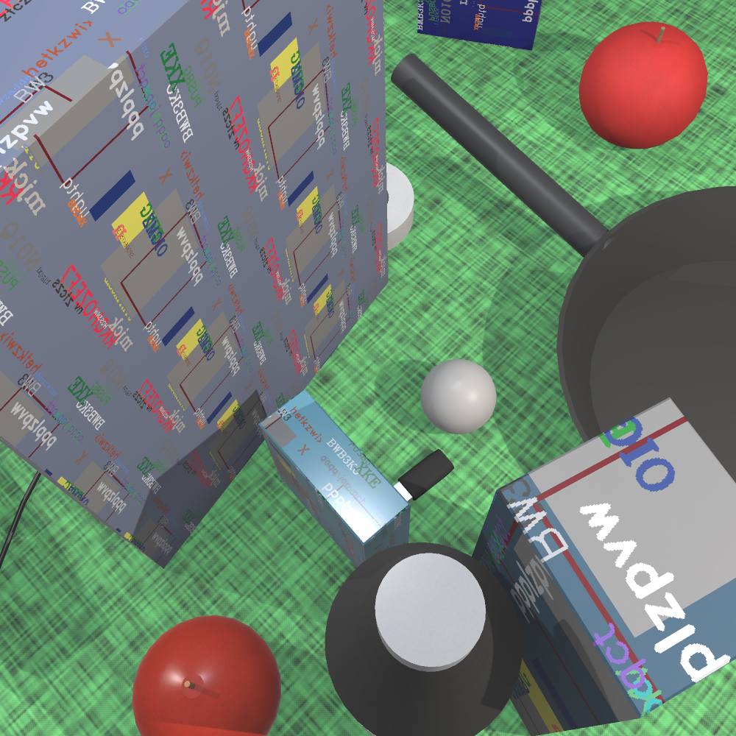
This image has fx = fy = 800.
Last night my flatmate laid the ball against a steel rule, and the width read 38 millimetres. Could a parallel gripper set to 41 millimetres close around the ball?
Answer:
Yes.
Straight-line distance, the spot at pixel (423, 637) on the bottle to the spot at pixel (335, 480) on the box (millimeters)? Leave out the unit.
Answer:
144
